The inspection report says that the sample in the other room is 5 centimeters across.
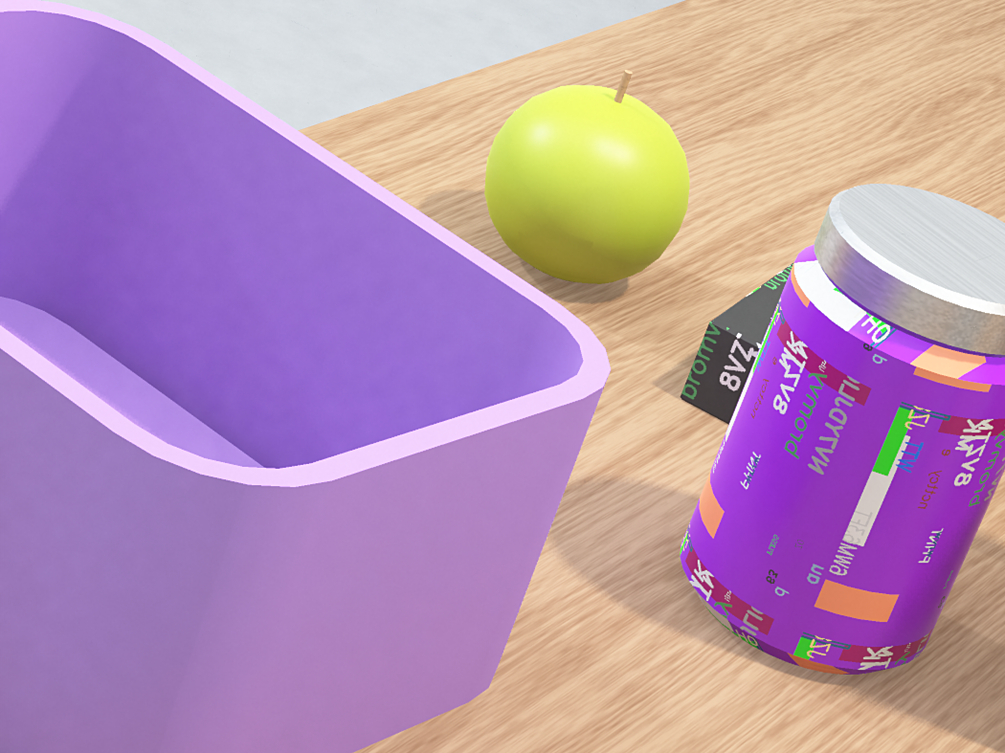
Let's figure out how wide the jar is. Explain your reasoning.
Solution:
Depth: about 83.2 cm
Edges: (748, 376), (997, 487)
Apparent span = sqrt((997 - 748)^2 + (487 - 376)^2) = 273 px
Focal length: about 3240 px
Actual span = depth * apparent span / focal length = 83.2 * 273 / 3240 = 7.0 cm
